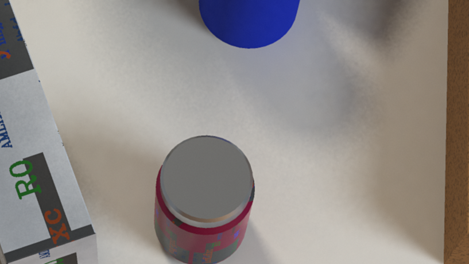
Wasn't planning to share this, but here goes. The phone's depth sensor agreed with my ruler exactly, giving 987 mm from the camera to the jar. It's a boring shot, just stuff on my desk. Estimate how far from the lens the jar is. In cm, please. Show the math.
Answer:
Depth = 98.7 cm, as given
Answer: 98.7 cm
